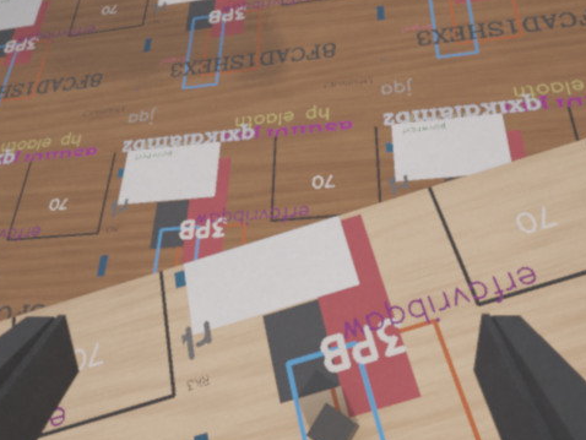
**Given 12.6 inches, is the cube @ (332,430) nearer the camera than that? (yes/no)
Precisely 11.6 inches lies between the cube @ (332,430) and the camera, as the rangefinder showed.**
yes

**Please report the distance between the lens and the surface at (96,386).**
14.2 inches

